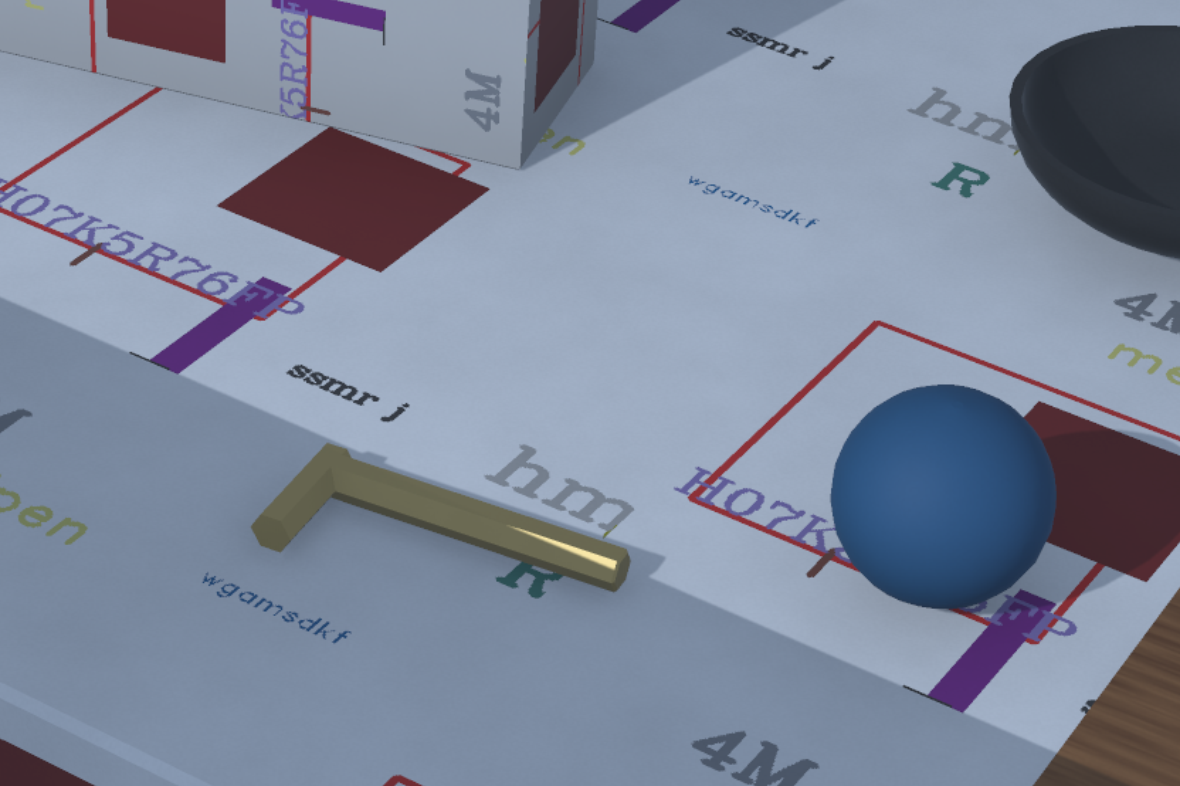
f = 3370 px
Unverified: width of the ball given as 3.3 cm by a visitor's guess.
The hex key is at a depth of 70 cm.
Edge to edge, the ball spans 4.5 cm.
